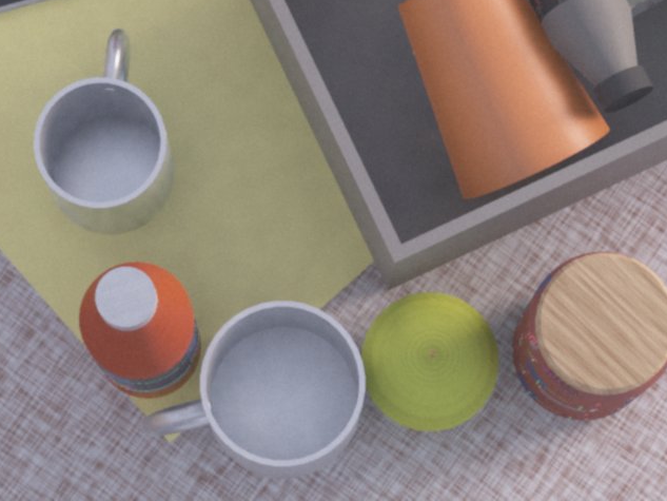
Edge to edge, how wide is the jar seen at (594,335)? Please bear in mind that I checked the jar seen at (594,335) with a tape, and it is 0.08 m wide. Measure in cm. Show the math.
True size: about 8.0 cm (from the question)
So the width is 8.0 cm.
